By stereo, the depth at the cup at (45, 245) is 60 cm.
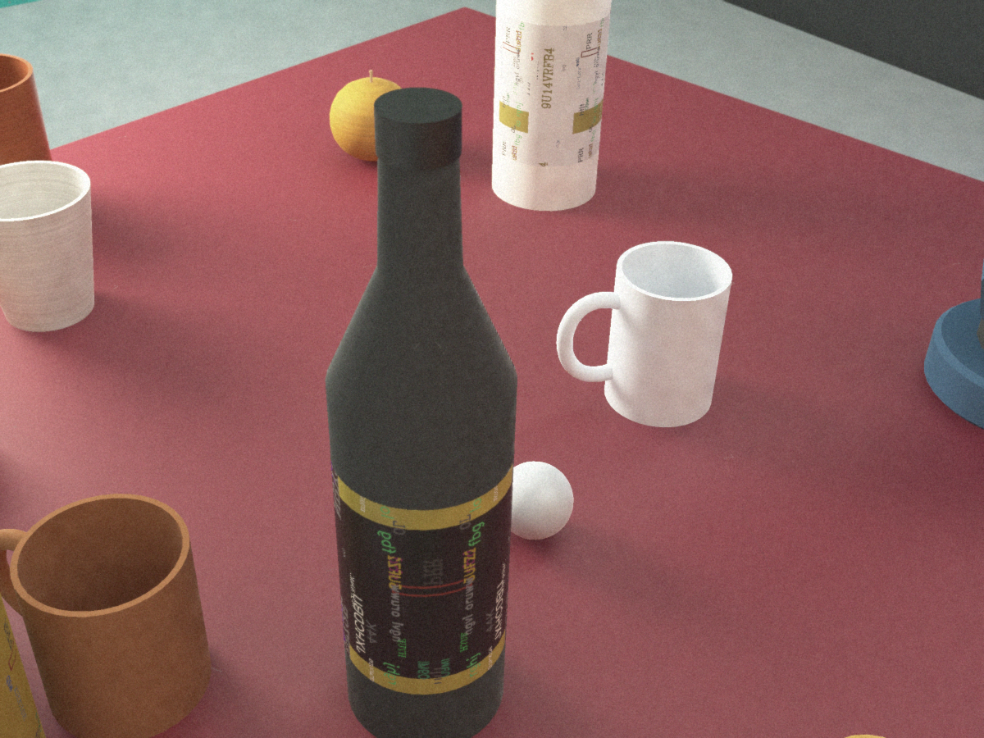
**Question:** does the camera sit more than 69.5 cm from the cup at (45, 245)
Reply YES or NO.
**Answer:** NO

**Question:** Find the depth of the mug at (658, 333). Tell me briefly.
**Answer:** 55 cm.

